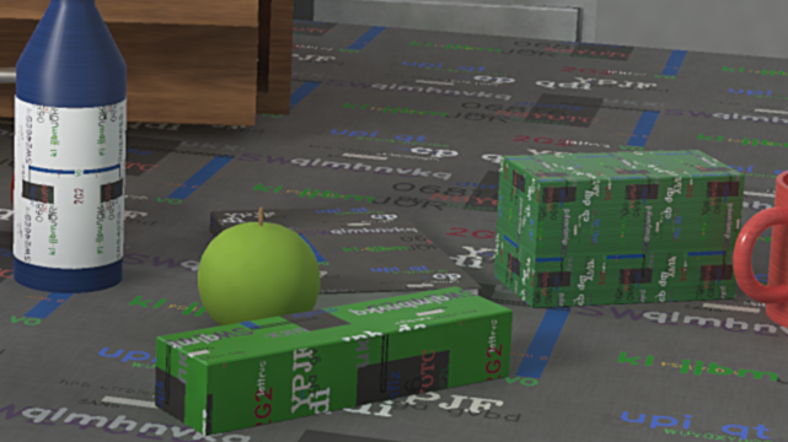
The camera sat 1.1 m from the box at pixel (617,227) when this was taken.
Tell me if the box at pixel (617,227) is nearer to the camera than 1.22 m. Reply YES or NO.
YES
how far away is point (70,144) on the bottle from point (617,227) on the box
0.26 m
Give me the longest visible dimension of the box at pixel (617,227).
0.12 m
